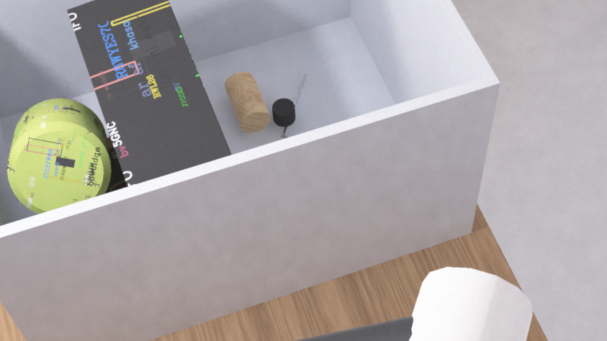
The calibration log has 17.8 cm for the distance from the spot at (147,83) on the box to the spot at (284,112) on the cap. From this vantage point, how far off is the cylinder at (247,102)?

Roughly 80.8 cm.

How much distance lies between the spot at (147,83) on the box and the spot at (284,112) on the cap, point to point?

17.8 cm.

